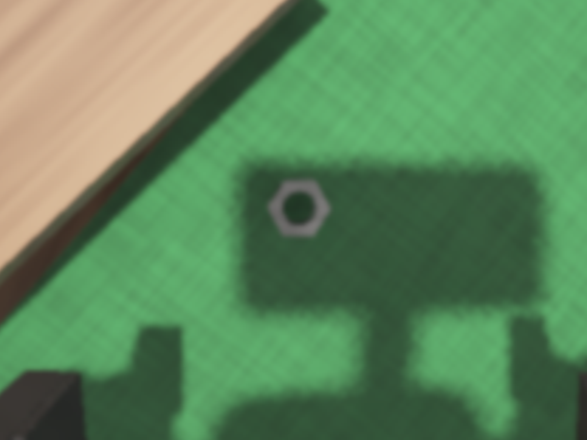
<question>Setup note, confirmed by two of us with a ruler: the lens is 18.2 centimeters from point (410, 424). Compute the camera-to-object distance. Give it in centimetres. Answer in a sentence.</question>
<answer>Along the camera's viewing axis, point (410, 424) is 18.2 centimetres out.</answer>
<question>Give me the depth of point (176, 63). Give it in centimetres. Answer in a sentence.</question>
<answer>Relative to the camera, point (176, 63) sits at a depth of 13.4 centimetres.</answer>
